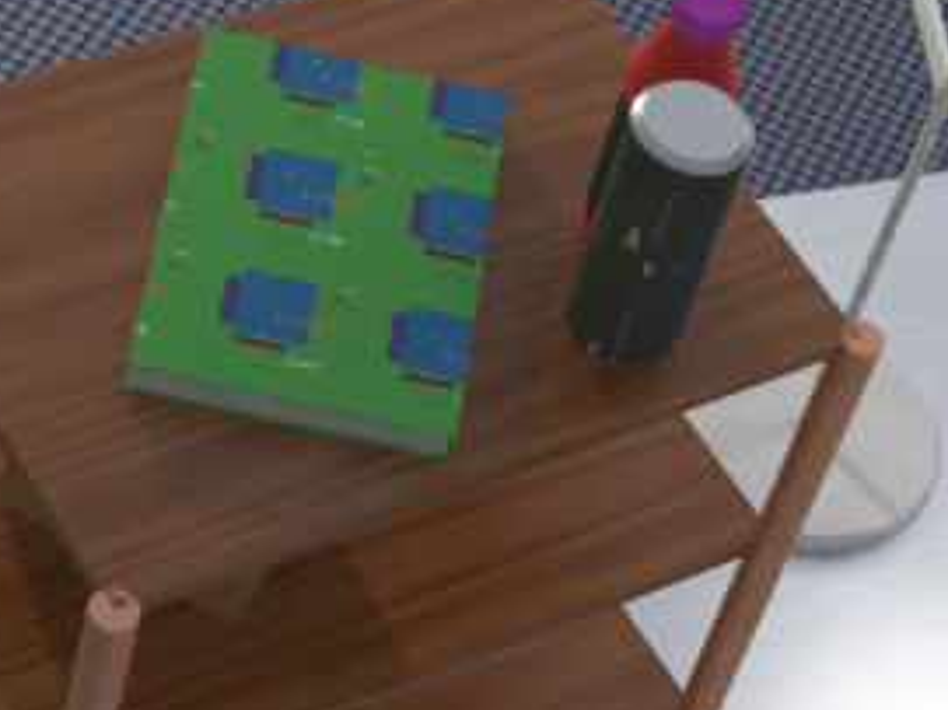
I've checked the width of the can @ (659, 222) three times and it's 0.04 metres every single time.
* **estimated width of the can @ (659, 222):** 0.04 metres
